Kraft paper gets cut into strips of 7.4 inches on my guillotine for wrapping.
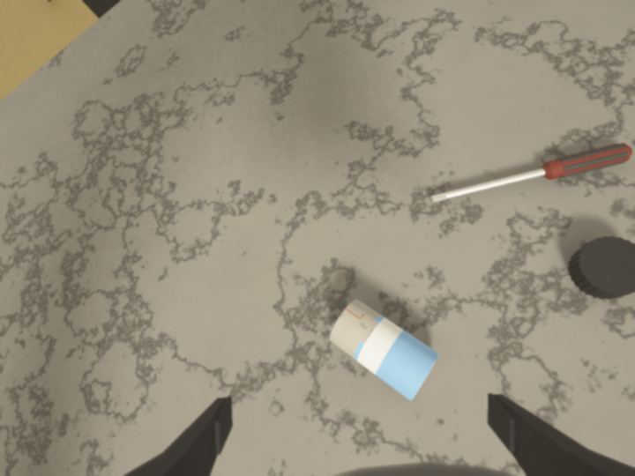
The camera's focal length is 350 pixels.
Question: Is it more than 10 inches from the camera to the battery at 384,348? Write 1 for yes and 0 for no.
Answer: 0

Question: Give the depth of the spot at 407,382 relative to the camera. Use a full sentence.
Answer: Measured from the camera, the spot at 407,382 is 7.9 inches away.

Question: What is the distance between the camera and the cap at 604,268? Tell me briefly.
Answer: The cap at 604,268 is at a depth of 8 inches.

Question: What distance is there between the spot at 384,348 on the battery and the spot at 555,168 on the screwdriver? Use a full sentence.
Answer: Going straight from the spot at 384,348 on the battery to the spot at 555,168 on the screwdriver covers 6.5 inches.

